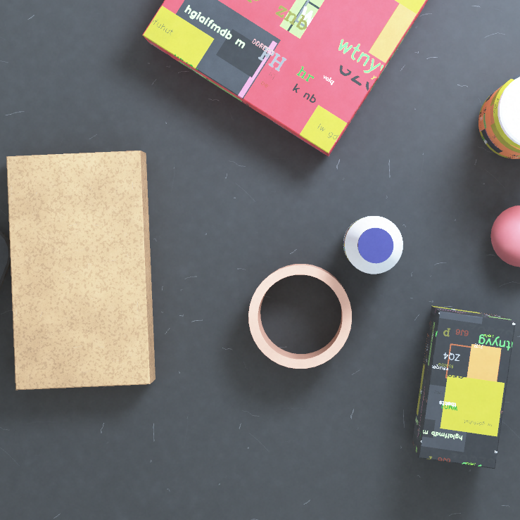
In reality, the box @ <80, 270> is 12.5 cm wide.
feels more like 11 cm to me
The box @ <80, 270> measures 12.5 cm across.
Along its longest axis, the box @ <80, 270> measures 21.1 cm.
